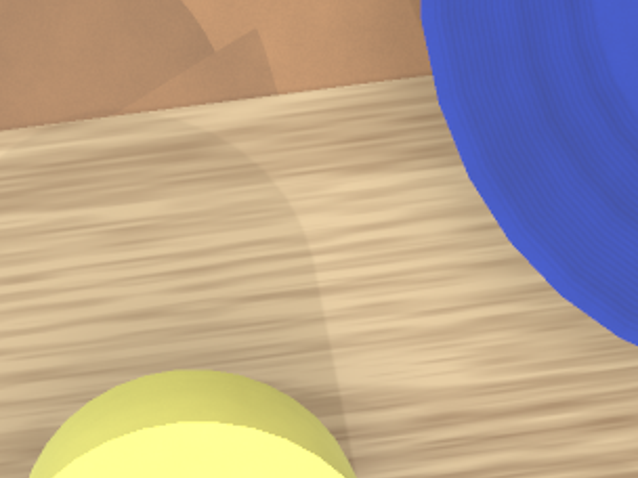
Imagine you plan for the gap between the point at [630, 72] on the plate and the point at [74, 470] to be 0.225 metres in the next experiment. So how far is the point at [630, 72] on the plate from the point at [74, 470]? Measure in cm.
20
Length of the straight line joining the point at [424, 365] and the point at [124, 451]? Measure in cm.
10.7
